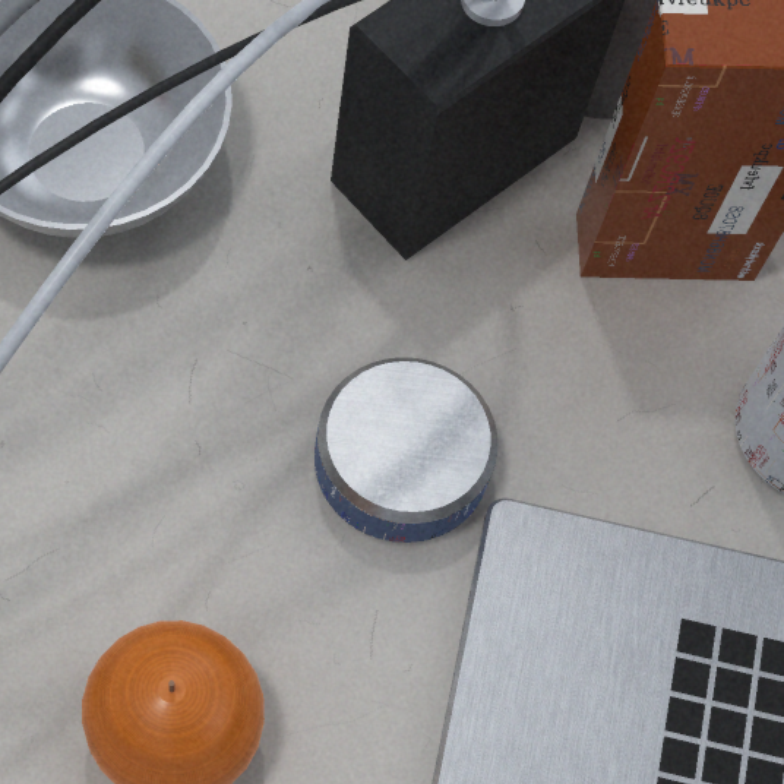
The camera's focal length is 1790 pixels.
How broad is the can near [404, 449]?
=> approx. 8.5 centimetres
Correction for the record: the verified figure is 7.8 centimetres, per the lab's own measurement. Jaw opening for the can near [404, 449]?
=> 7.8 centimetres
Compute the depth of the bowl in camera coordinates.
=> approx. 87.7 centimetres
